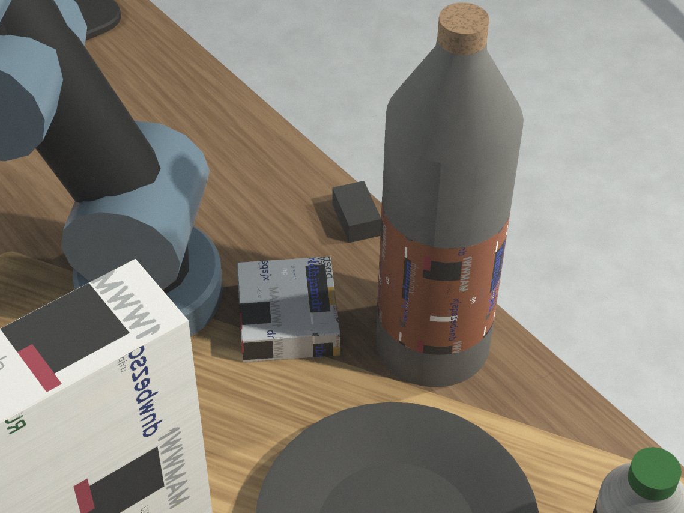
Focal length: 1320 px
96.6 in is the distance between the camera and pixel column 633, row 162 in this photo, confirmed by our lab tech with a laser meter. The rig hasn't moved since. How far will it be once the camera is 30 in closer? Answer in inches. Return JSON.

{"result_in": 66.6}

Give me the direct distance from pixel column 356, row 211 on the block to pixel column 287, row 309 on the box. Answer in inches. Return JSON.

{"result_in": 5.2}

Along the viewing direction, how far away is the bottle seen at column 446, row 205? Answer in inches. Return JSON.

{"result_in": 35.6}

